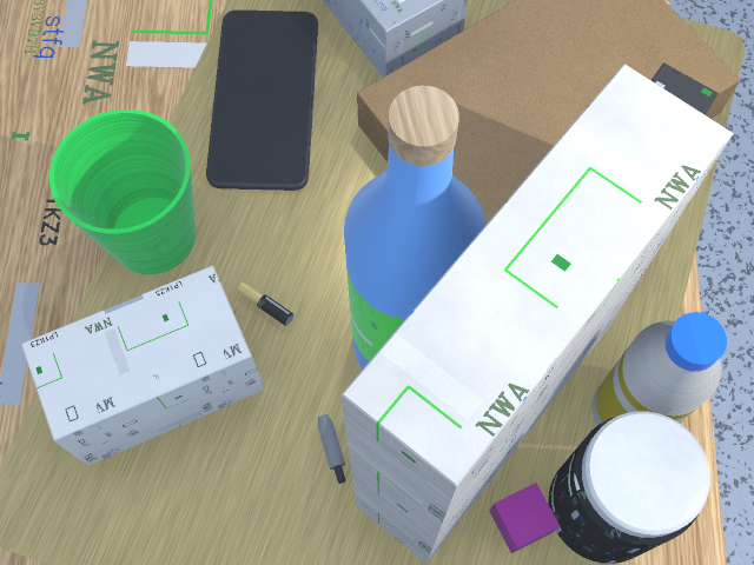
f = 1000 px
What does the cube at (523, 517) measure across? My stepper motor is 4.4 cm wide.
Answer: It measures about 3.5 cm.
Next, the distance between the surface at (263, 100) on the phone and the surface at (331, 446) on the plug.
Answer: Approximately 27.6 cm.
